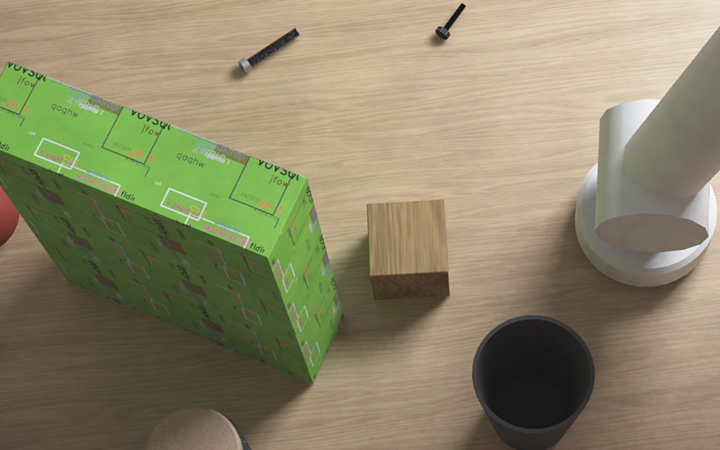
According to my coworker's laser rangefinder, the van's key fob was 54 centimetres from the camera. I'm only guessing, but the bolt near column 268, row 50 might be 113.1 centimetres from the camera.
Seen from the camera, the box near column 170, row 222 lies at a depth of 111.1 centimetres.
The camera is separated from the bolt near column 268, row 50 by 145 centimetres.
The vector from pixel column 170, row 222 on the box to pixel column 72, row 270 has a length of 26.6 centimetres.
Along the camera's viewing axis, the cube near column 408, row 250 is 133.2 centimetres out.
